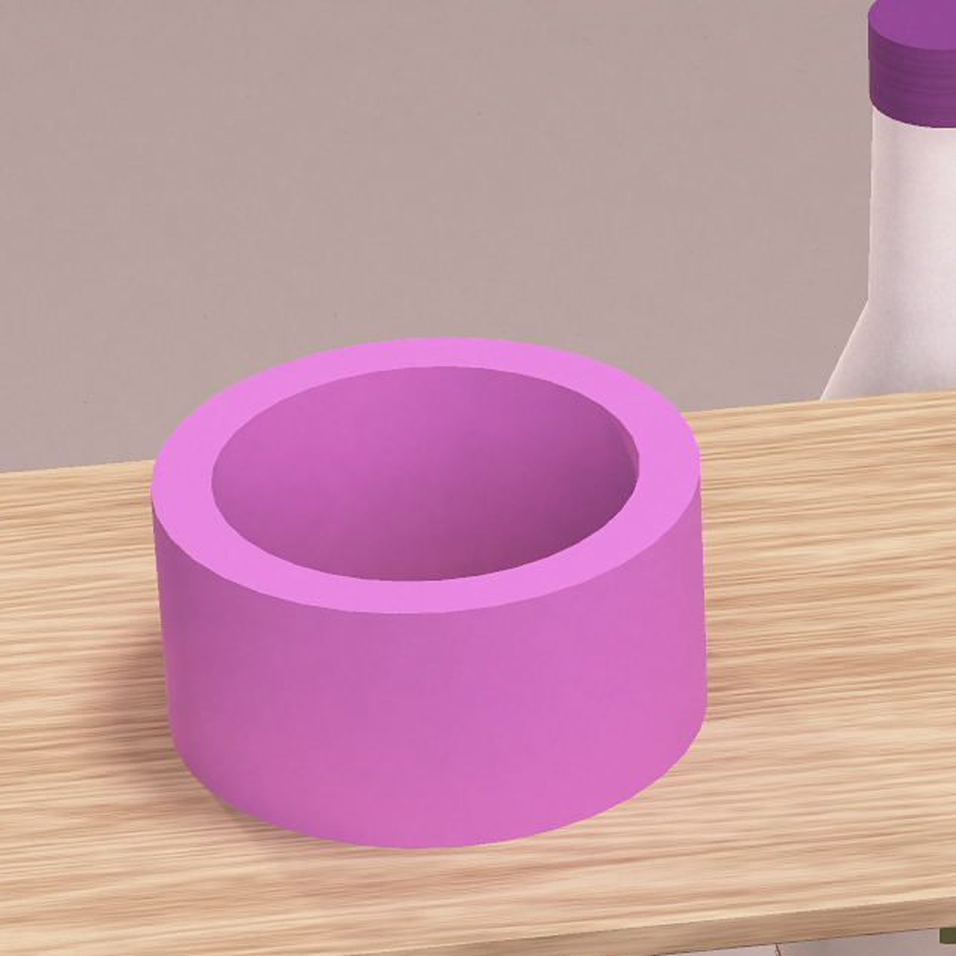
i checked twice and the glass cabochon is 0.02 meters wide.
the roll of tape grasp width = 0.1 meters
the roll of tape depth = 1.23 meters
